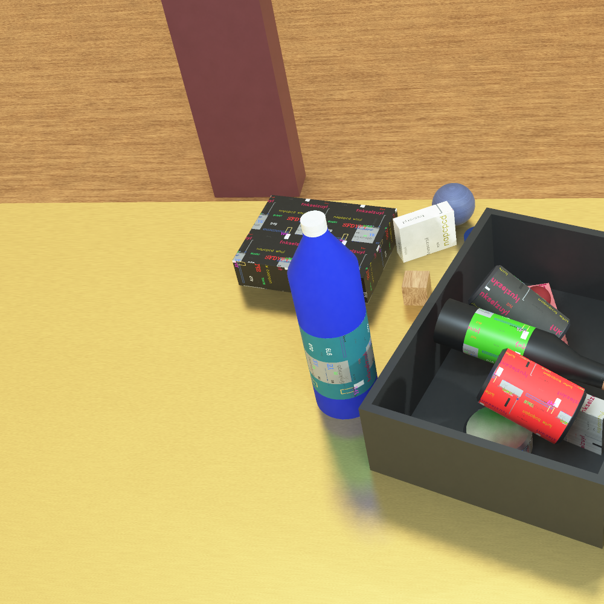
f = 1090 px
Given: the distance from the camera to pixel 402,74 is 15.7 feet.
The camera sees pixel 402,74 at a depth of 15.7 feet.
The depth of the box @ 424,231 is 7.1 feet.
